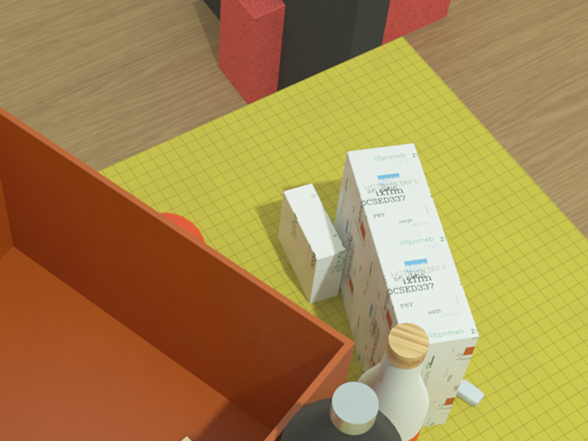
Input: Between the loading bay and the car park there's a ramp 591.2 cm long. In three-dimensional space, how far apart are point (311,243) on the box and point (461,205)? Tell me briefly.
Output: About 21.1 cm, straight-line.
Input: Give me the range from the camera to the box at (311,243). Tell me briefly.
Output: Roughly 116 cm from the viewpoint.
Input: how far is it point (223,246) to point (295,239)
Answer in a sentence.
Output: That's roughly 8.7 cm.
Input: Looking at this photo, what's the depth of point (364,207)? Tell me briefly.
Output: 108.7 cm or so.
